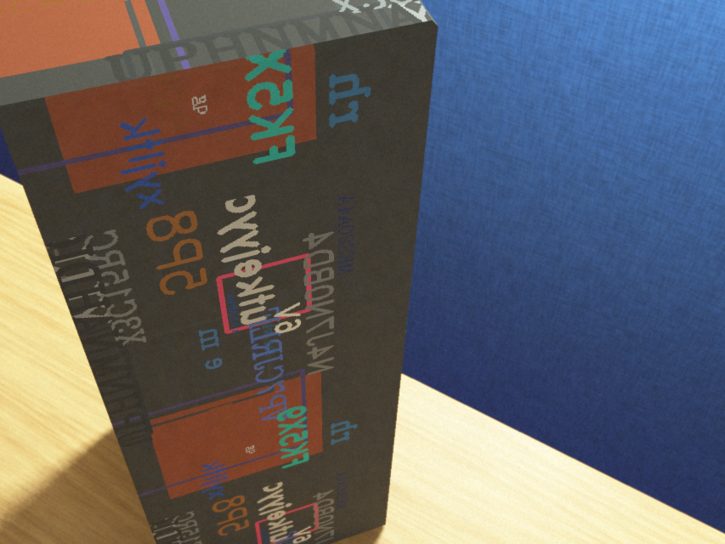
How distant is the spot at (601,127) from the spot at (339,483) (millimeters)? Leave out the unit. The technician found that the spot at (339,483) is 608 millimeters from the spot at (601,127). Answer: 608
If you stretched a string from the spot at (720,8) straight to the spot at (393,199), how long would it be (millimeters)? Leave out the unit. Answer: 597
